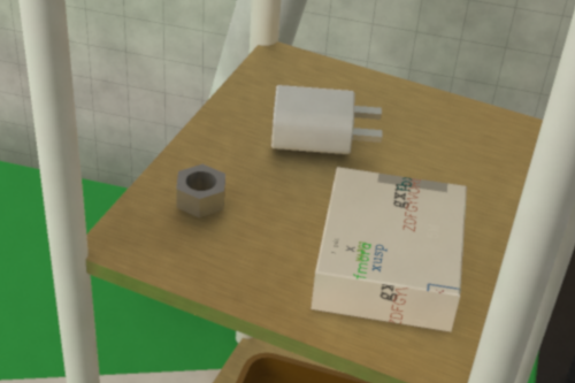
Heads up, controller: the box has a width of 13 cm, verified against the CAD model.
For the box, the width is 13 cm.
